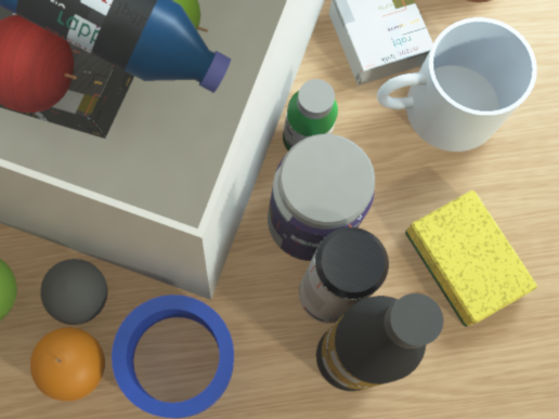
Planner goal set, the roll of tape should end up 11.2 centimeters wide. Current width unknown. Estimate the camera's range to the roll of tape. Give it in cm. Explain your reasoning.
Physical span ~ 9.9 cm
Endpoints: (112, 356), (233, 356)
Apparent span = 233 - 112 = 121 px
Focal length ~ 720 px
Depth = focal length * physical span / apparent span = 720 * 9.9 / 121 = 58.9 cm
